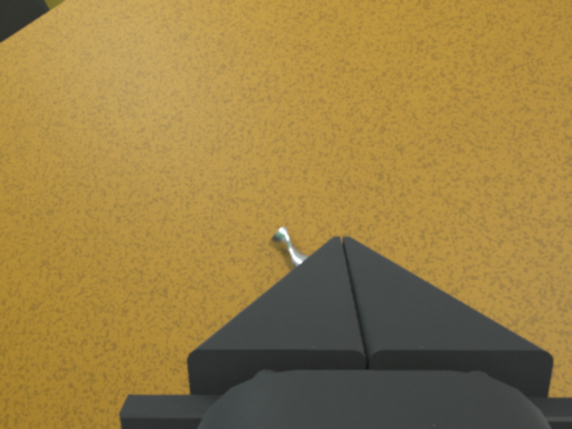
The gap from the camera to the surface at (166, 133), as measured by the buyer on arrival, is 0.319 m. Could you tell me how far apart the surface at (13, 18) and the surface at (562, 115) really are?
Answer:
1.68 m
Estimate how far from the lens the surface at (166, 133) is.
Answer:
0.319 m
